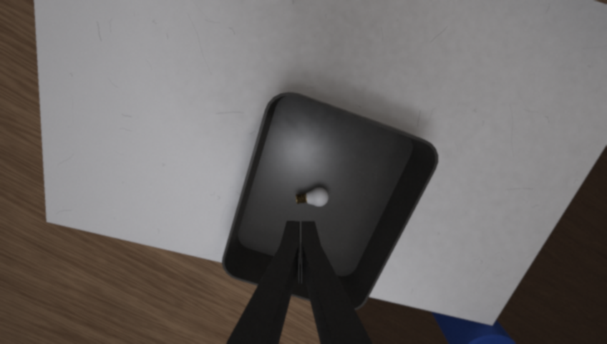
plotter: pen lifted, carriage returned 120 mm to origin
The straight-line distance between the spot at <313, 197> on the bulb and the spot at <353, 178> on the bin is 59 mm.
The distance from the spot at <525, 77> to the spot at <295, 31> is 271 mm.
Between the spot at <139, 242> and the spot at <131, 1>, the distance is 312 mm.
